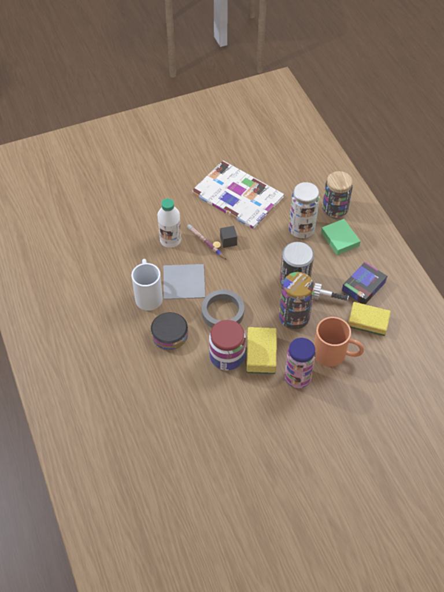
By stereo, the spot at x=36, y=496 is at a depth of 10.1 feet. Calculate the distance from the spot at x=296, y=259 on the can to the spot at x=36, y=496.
4.7 feet

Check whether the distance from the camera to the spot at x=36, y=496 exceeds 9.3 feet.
yes

